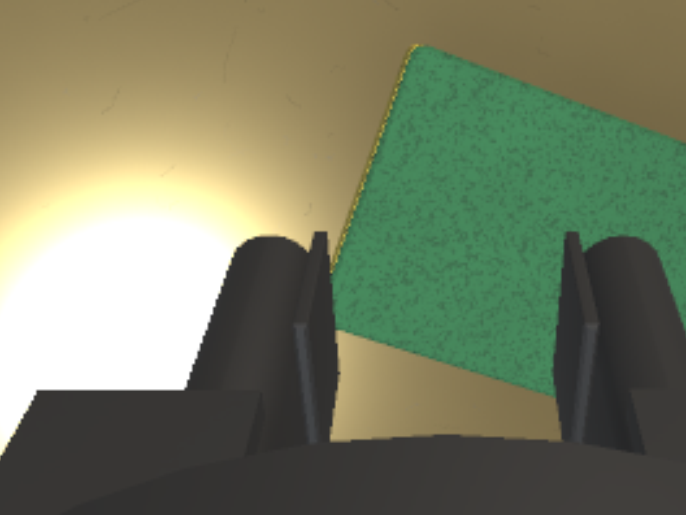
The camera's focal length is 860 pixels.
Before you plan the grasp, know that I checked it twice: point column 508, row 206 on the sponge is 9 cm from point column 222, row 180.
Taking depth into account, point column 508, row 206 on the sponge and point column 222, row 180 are 9 cm apart.
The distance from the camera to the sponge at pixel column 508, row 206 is 23.7 cm.
